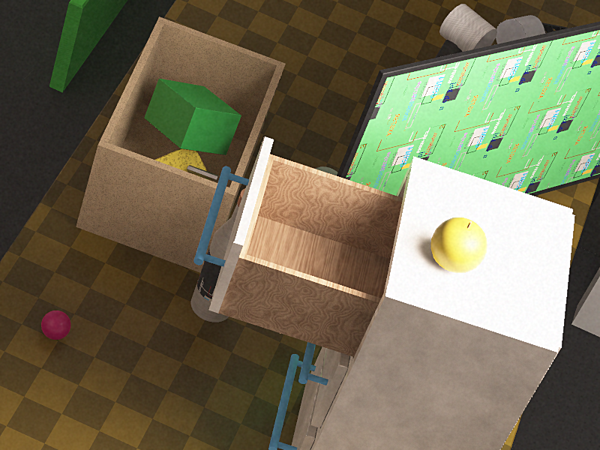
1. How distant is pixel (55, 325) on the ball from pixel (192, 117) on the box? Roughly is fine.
0.4 m
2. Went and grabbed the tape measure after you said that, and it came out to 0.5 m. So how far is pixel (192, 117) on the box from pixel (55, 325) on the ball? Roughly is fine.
0.5 m
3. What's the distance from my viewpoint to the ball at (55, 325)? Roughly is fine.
3.3 m
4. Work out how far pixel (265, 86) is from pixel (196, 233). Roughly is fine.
0.4 m
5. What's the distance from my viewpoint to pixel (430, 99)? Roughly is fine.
3.2 m
